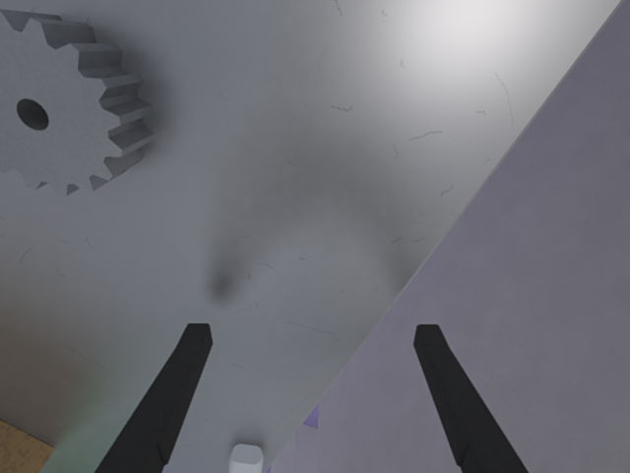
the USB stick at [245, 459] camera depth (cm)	16.1
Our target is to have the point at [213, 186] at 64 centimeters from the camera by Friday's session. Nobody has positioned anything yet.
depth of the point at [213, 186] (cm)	9.6
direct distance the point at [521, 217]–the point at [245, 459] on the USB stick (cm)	53.8
